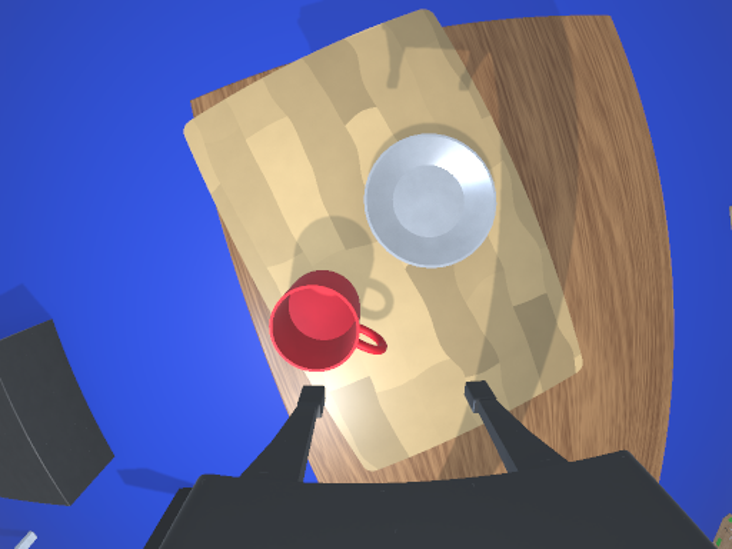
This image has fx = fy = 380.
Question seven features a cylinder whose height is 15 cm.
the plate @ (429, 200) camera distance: 43 cm.
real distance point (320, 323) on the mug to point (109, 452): 145 cm.
